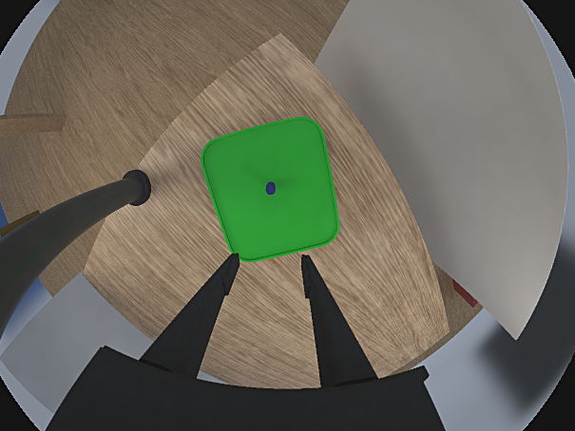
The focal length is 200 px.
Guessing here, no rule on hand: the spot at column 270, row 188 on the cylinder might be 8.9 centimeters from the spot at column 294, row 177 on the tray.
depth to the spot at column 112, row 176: 121.7 centimeters
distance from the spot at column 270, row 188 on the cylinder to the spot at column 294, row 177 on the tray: 7.2 centimeters
